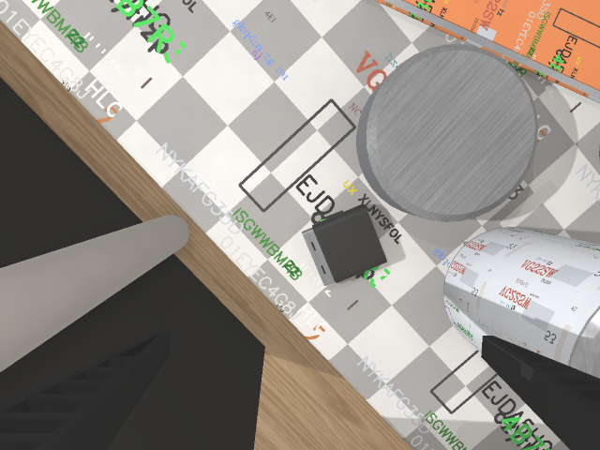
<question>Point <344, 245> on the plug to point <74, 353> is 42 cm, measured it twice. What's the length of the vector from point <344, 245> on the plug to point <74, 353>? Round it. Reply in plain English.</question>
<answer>The segment joining point <344, 245> on the plug and point <74, 353> has a length of 42 cm.</answer>
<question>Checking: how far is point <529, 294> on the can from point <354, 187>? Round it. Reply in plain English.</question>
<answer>The 3D distance between point <529, 294> on the can and point <354, 187> comes to 10 cm.</answer>
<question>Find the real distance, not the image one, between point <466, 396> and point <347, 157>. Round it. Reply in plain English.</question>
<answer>From point <466, 396> to point <347, 157> it is 16 cm.</answer>
